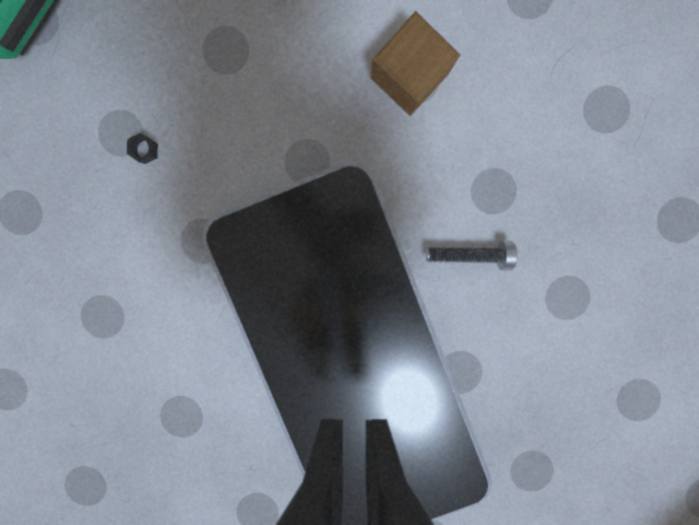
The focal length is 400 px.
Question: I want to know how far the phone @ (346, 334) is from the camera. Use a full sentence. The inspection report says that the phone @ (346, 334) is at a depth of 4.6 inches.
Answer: Along the camera's viewing axis, the phone @ (346, 334) is 4.6 inches out.

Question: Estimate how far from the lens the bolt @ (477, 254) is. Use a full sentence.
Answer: The bolt @ (477, 254) is at a depth of 4.5 inches.

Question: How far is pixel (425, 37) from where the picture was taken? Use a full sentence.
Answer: Relative to the camera, pixel (425, 37) sits at a depth of 3.9 inches.

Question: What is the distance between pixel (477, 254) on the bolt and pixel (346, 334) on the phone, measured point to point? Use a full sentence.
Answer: A string stretched from pixel (477, 254) on the bolt to pixel (346, 334) on the phone would measure 1.7 inches.

